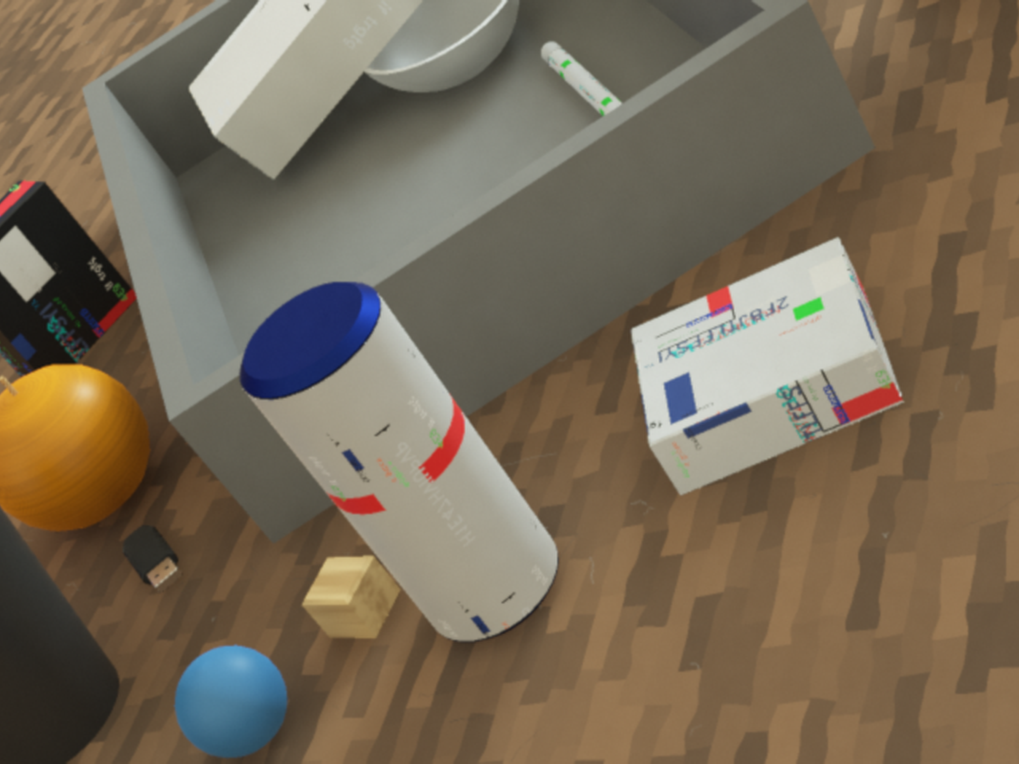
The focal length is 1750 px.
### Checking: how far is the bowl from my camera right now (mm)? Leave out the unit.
992

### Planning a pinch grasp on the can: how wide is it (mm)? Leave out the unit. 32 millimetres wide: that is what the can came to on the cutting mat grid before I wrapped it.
32

